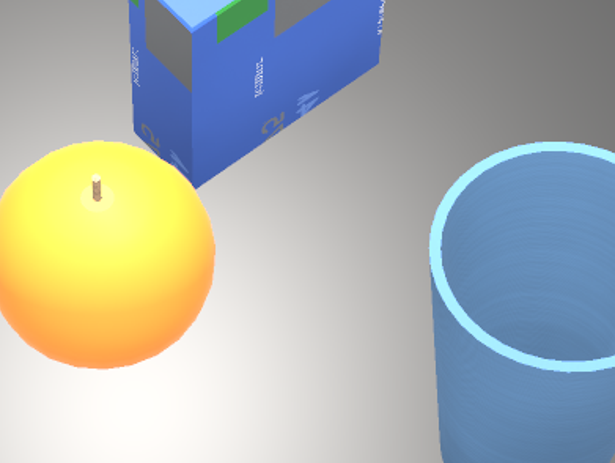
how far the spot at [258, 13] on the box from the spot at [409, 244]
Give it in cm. around 9.1cm
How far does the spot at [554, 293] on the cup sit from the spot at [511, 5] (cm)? around 14.1cm
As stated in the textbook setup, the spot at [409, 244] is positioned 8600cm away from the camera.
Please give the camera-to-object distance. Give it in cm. 8600cm can't be right. It looks like about 81.7cm.
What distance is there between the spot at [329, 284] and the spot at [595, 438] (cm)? around 11.9cm
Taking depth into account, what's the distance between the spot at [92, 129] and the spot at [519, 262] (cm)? around 16cm
